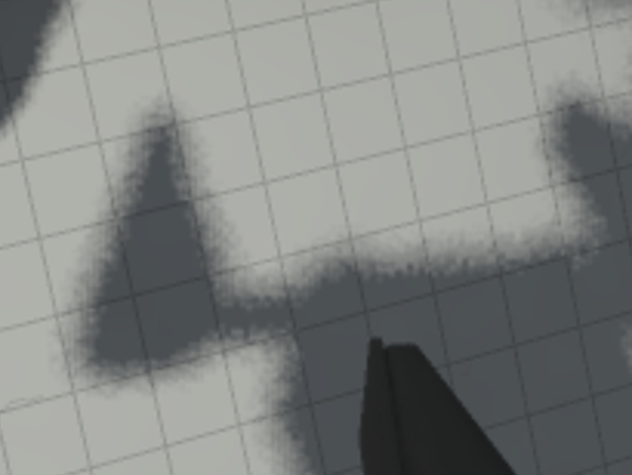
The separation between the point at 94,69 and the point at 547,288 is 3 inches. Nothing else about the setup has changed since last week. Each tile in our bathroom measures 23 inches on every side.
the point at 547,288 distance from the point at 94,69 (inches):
3
